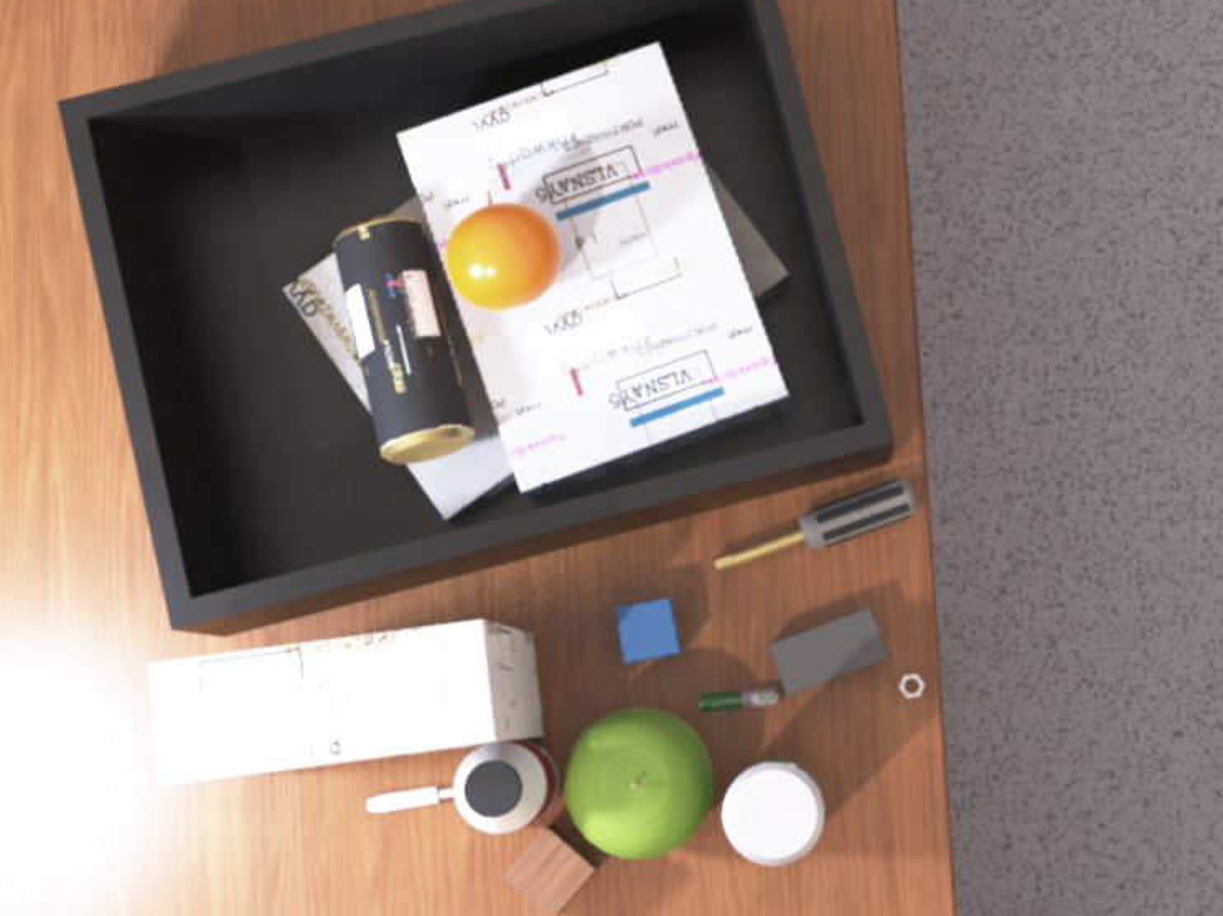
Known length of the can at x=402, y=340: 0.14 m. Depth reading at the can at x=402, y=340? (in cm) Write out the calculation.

Real size ≈ 14.0 cm (your figure)
Opposite edges: (373, 217), (431, 458)
Size in pixels = sqrt((431 - 373)^2 + (458 - 217)^2) = 248 px
Focal length ≈ 2420 px
Depth = focal length * real size / size in pixels = 2420 * 14.0 / 248 = 136.6 cm
